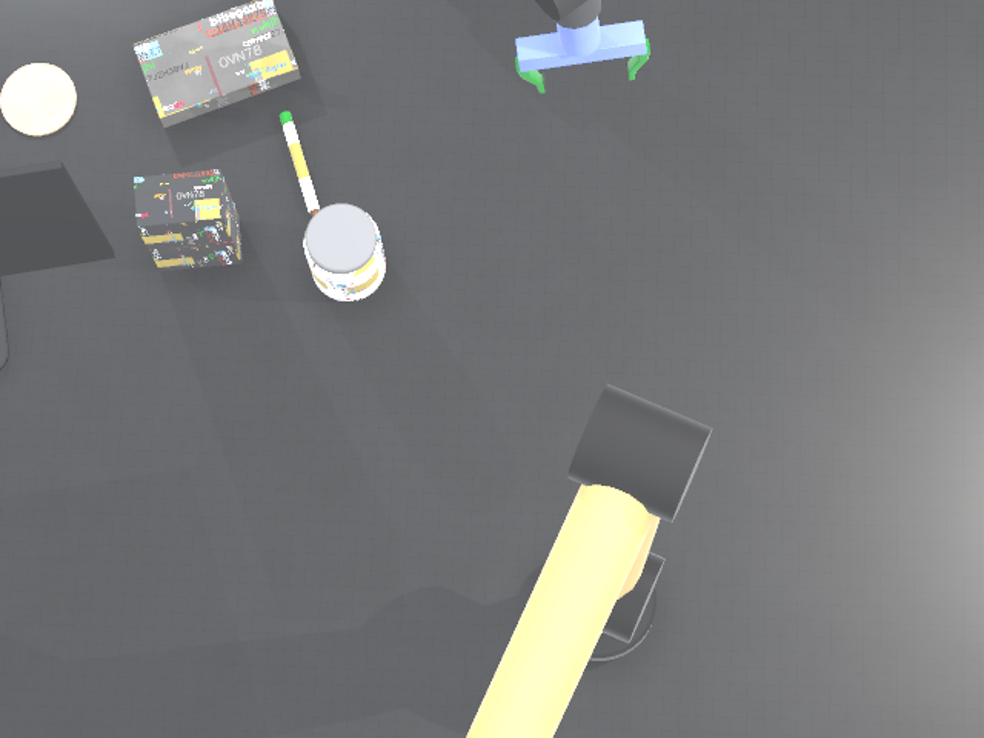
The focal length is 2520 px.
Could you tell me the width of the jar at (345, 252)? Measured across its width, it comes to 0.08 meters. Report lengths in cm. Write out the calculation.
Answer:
True size = 8.0 cm, as given
No estimate is needed, so the answer is 8.0 cm.
